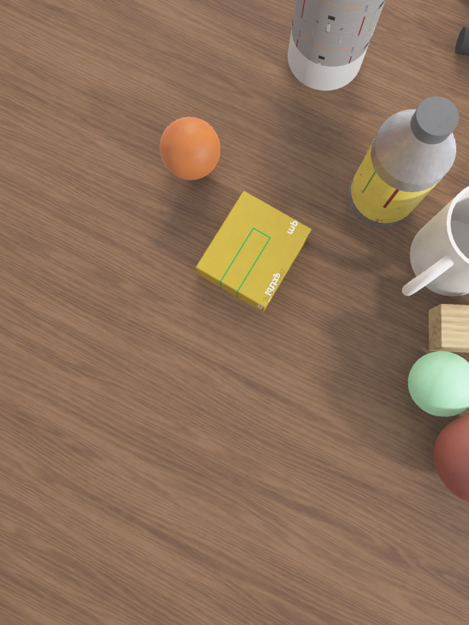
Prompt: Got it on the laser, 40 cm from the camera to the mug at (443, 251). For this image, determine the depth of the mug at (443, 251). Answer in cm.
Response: It's 40 cm, as stated.

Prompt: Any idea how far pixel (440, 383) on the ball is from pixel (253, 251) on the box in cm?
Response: 17.6 cm

